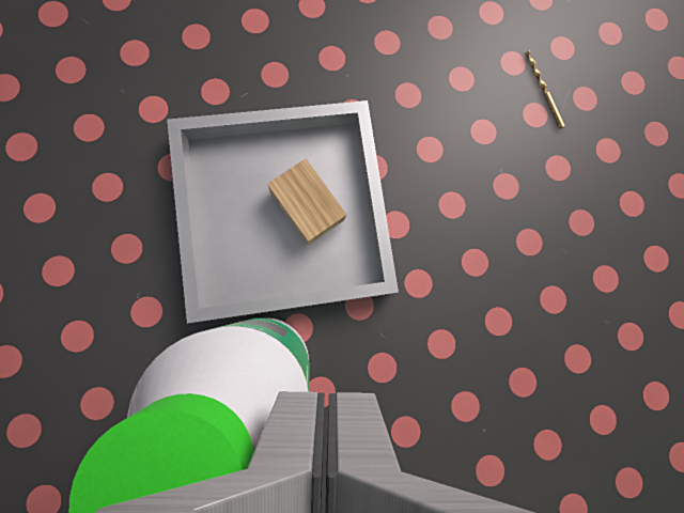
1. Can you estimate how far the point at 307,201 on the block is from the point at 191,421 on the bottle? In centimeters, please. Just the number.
15.7
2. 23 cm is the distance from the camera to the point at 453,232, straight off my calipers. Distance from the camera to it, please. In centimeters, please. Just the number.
23
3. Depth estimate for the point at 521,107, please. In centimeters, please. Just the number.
24.4
